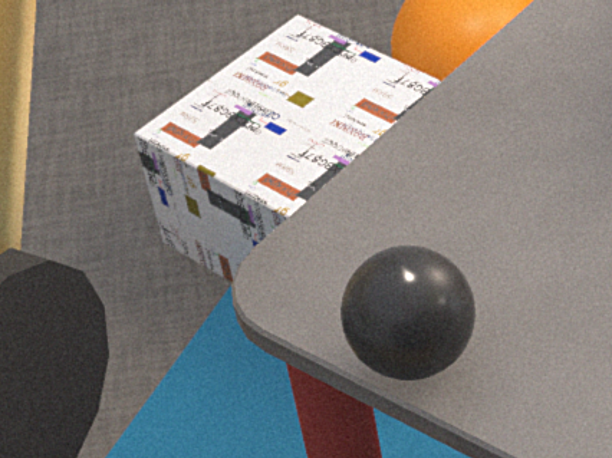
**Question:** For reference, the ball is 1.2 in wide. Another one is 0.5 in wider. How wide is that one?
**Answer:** 1.7 in

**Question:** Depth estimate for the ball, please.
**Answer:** 17.2 in

